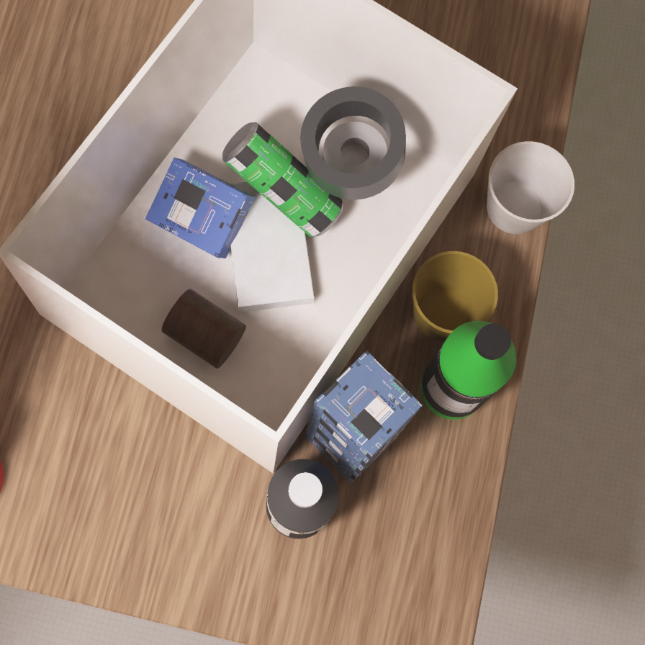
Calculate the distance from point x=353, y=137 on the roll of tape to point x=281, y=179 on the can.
0.13 m

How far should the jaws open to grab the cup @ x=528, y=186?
0.09 m

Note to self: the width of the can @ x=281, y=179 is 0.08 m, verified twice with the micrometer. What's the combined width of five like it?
0.4 m

